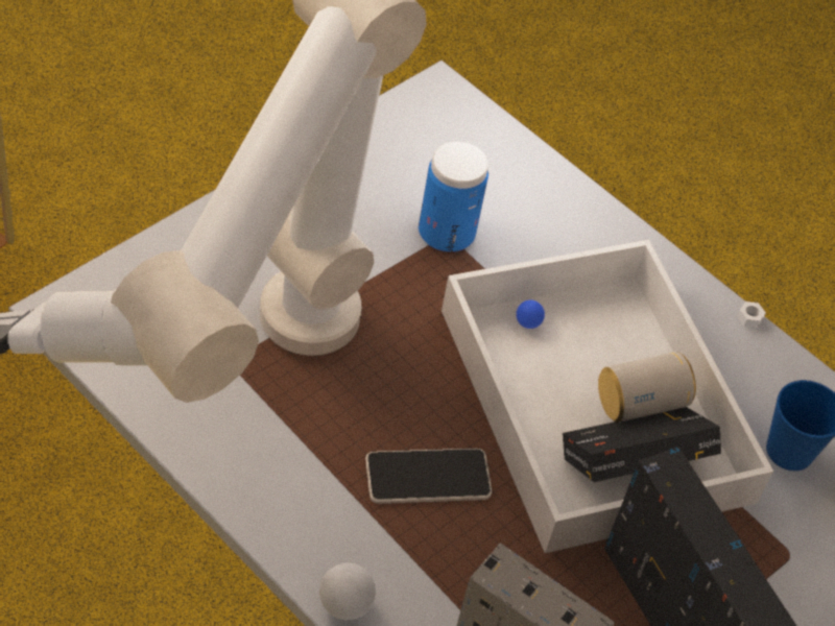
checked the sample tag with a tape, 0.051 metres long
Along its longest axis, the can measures 0.13 metres.
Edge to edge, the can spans 0.07 metres.
